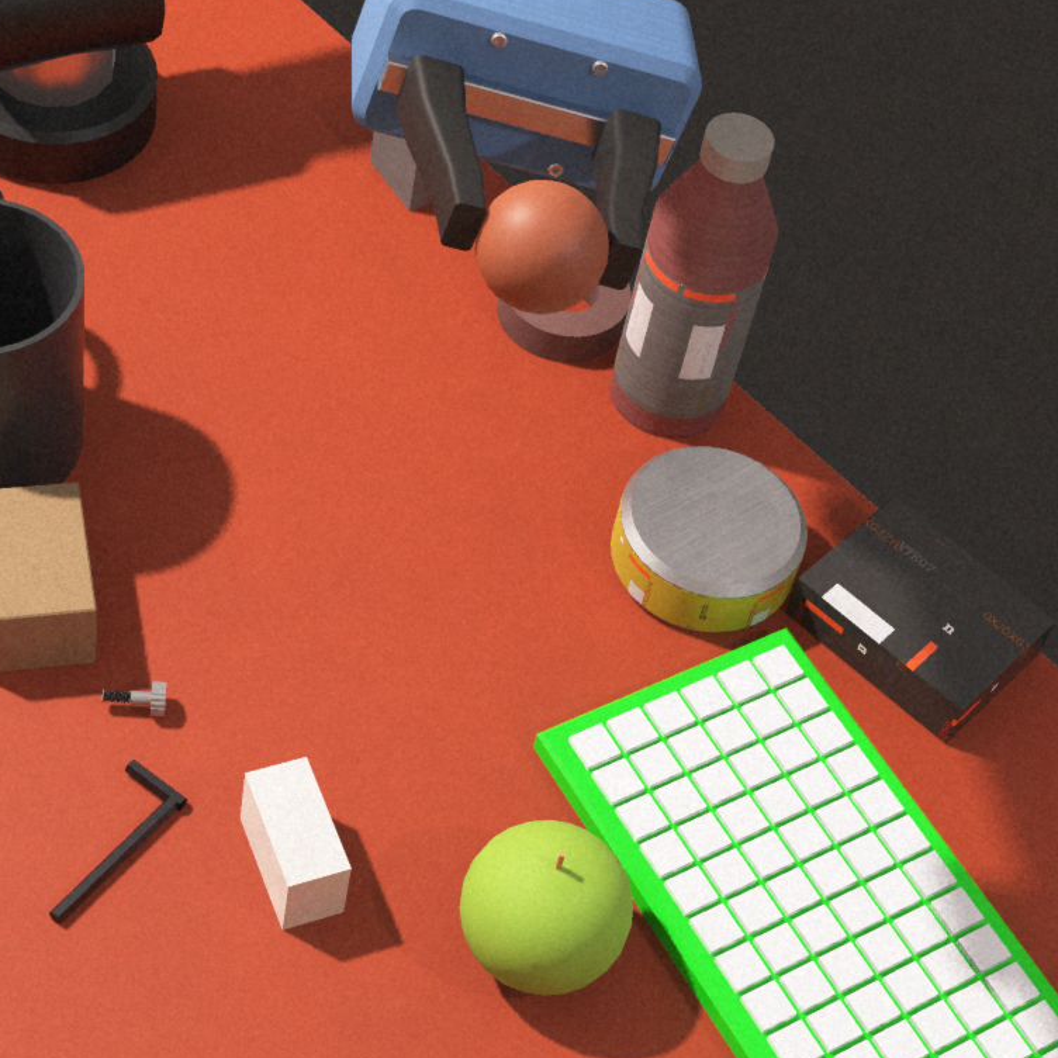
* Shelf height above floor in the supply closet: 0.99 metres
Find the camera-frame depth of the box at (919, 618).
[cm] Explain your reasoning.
Real size ≈ 9.7 cm
Opposite edges: (835, 547), (1005, 686)
Size in the image = √((1005 - 835)² + (686 - 547)²) = 220 px
Focal length ≈ 2520 px
Depth = focal length · real size / size in the image = 2520 · 9.7 / 220 = 111.1 cm
